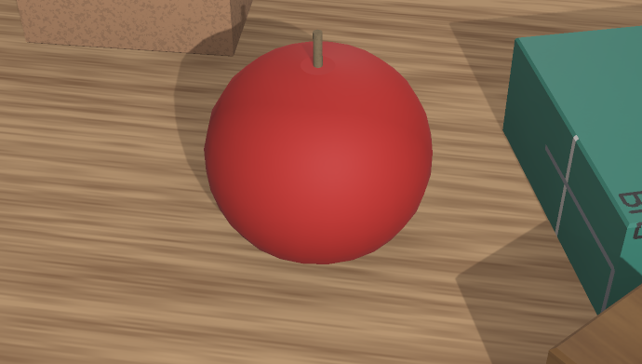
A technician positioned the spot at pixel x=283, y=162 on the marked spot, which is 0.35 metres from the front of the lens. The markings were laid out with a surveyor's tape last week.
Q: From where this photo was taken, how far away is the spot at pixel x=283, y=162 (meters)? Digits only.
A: 0.35
